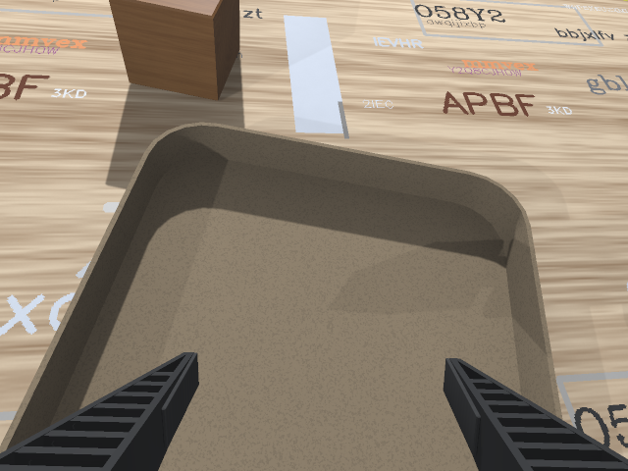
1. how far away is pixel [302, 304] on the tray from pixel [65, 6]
about 0.274 meters
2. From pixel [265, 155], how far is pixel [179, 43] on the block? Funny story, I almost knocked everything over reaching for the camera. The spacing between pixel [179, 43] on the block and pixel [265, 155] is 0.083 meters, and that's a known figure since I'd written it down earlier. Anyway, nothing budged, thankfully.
0.083 meters
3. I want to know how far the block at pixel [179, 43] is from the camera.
about 0.264 meters
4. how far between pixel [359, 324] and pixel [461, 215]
about 0.094 meters
